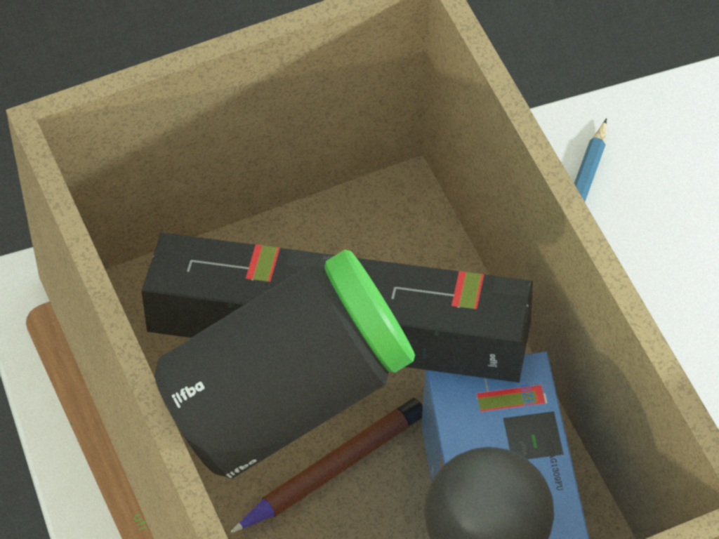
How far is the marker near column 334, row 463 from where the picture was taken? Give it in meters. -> 1.39
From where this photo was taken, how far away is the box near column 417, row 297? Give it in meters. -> 1.33
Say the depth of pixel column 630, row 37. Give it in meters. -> 2.5
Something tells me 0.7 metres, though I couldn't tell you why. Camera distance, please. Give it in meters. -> 2.5
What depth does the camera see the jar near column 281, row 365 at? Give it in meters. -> 1.21
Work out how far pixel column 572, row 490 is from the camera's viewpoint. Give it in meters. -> 1.31
